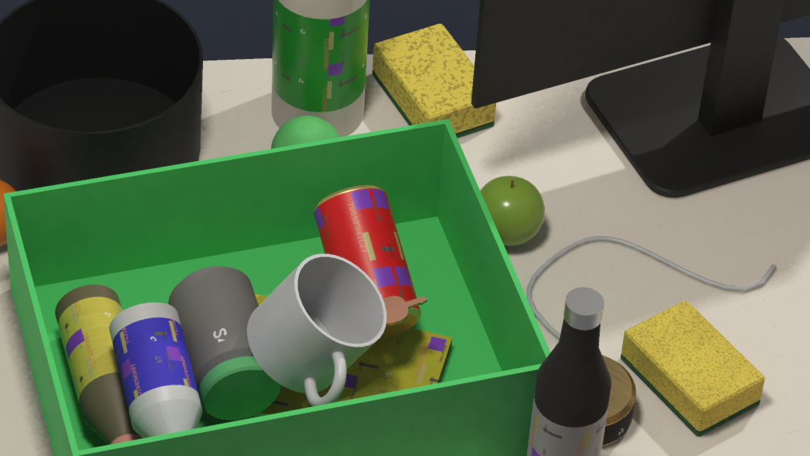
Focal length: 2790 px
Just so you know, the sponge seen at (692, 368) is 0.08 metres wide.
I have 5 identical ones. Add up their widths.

0.4 metres

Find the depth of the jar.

2.4 metres

